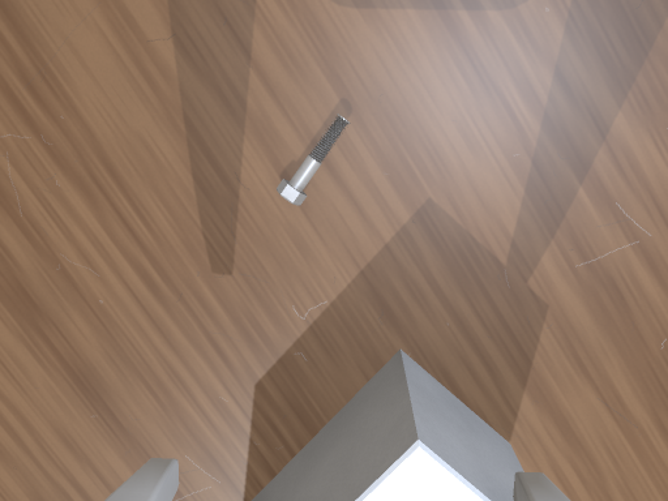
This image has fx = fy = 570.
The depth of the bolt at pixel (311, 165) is 171 mm.
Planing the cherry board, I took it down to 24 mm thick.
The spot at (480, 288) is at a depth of 183 mm.
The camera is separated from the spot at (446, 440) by 147 mm.
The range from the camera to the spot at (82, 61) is 173 mm.
